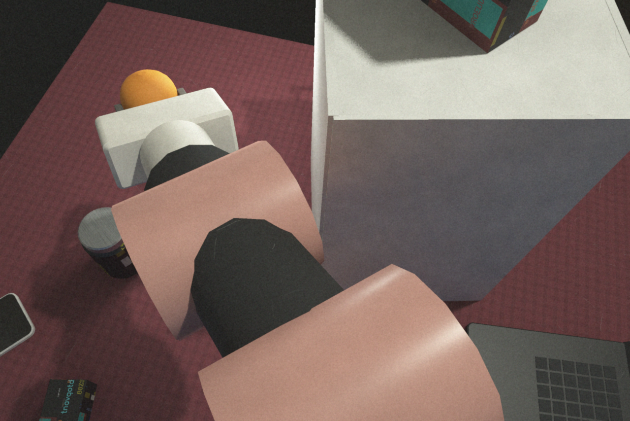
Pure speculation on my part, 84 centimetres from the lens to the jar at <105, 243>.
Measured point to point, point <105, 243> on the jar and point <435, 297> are 54.8 centimetres apart.
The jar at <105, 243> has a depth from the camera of 67.5 centimetres.
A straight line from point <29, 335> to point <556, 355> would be 74.7 centimetres long.
